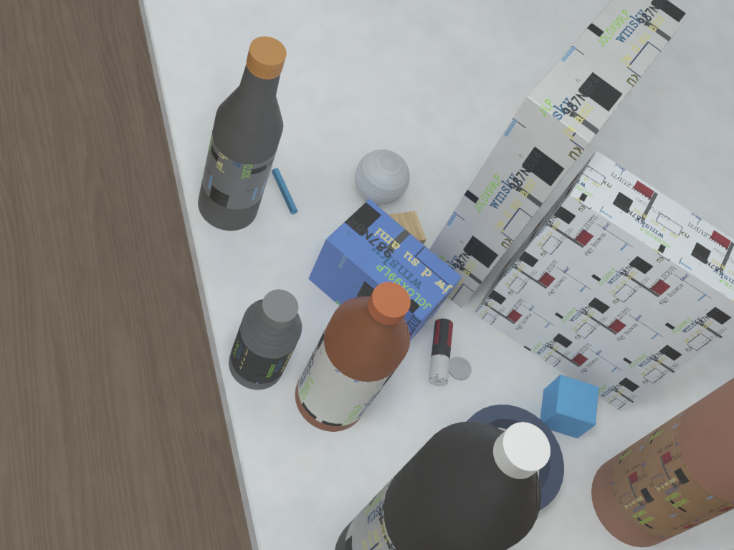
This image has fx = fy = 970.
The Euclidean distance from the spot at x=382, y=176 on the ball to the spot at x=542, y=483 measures 33.5 cm.
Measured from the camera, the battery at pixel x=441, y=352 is 92.7 cm away.
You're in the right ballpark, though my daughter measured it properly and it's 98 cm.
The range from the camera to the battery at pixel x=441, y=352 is 98 cm.
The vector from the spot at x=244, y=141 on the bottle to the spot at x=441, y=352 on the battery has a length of 29.2 cm.
